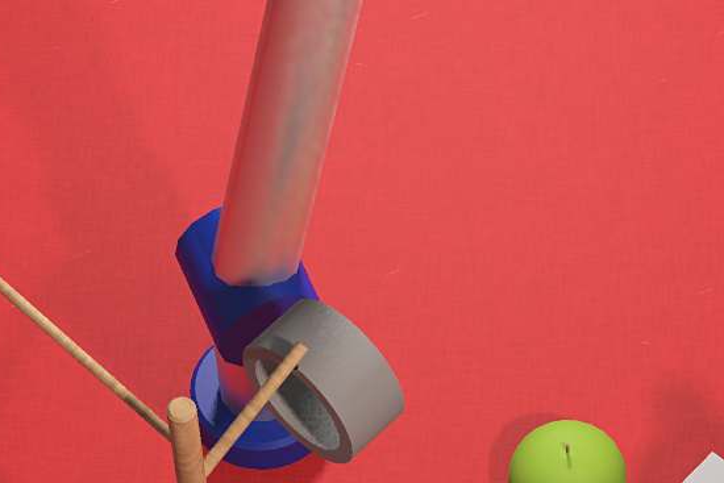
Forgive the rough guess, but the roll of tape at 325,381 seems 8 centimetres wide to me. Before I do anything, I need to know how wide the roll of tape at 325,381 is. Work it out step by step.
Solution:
Depth ≈ 285.9 cm
Edge pixels: (272, 324), (375, 436)
Size in pixels = √((375 - 272)² + (436 - 324)²) = 152 px
Focal length ≈ 4480 px
Actual size = depth × size in pixels / focal length = 285.9 × 152 / 4480 = 9.7 cm
